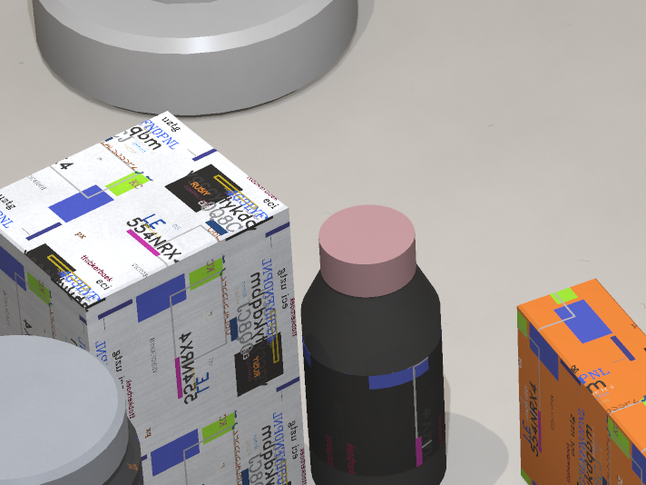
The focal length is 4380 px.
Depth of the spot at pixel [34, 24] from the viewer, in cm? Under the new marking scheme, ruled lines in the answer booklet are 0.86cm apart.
162cm

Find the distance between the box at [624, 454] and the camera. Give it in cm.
132cm

